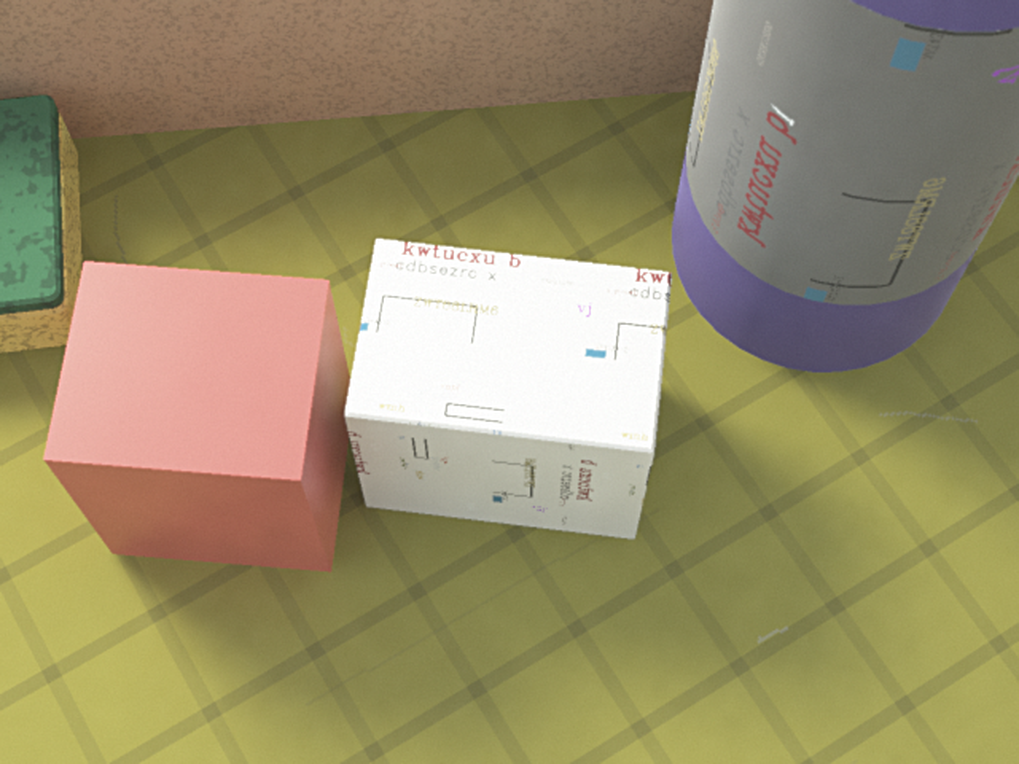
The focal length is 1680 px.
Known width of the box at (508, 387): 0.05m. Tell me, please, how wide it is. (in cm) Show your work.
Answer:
Physical size ≈ 5.0 cm (given)
Answer: 5.0 cm
